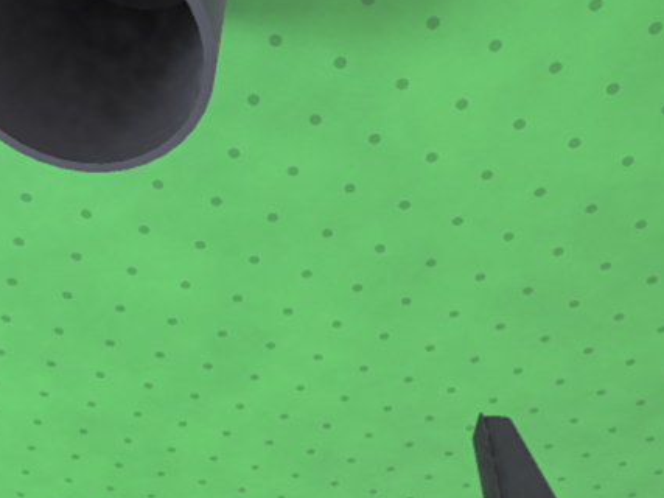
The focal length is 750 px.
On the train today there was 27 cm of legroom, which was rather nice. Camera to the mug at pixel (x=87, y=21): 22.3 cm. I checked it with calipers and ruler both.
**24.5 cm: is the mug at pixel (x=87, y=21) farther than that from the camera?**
no

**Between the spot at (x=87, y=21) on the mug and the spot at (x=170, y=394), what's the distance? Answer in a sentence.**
Measured point to point, the spot at (x=87, y=21) on the mug and the spot at (x=170, y=394) are 20.3 cm apart.

